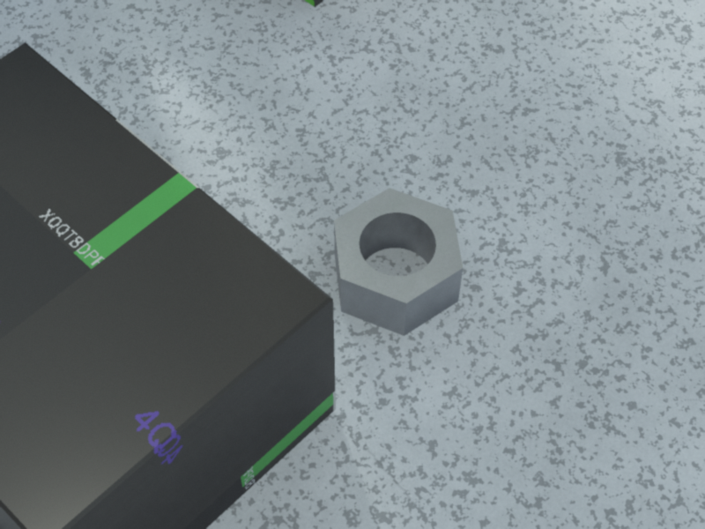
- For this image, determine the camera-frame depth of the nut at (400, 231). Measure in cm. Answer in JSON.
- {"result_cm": 33.8}
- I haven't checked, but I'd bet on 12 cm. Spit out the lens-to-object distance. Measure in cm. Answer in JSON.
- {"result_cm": 33.8}
